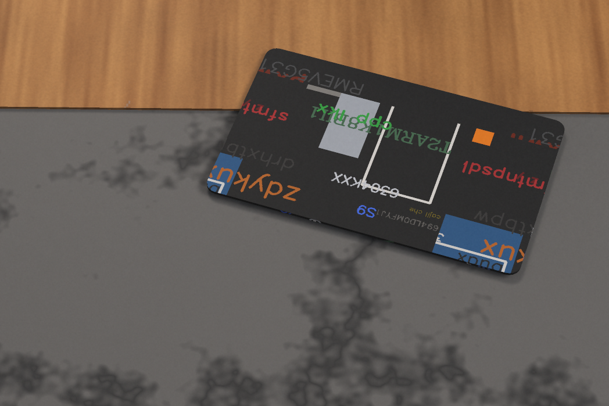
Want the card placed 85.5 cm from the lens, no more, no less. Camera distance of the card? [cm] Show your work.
True size ≈ 8.6 cm
Edges: (237, 115), (542, 200)
Size in pixels = √((542 - 237)² + (200 - 115)²) = 317 px
Focal length ≈ 1850 px
Distance from the camera = focal length × true size / size in pixels = 1850 × 8.6 / 317 = 50.2 cm
